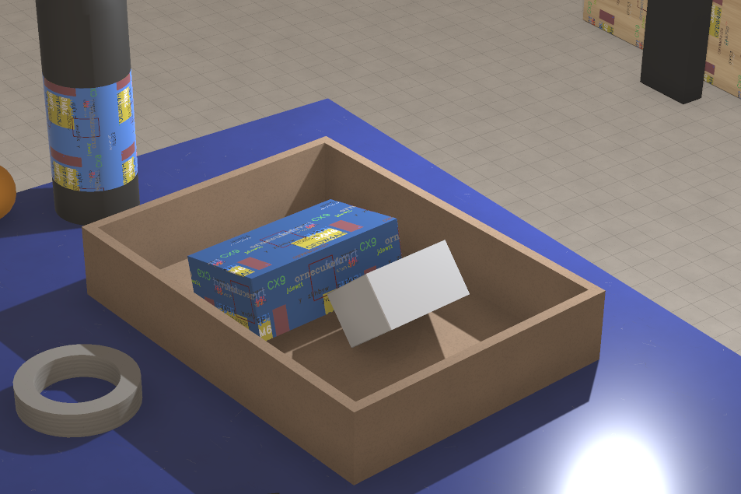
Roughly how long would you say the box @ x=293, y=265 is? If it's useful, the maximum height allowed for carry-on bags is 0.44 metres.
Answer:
0.19 metres
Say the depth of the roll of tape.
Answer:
1.63 metres
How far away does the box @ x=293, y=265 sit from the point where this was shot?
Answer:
1.74 metres
